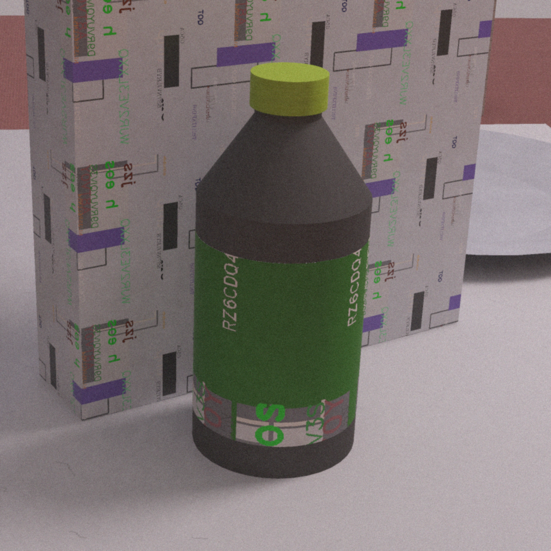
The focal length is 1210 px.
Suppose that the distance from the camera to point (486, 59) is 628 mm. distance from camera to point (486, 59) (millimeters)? 628 mm
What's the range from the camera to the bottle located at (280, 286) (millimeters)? 498 mm
